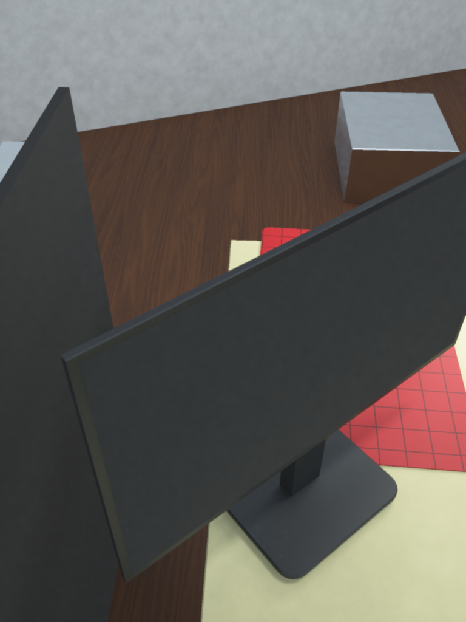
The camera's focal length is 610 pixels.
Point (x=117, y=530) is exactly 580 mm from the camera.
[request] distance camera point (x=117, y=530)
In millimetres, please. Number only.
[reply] 580
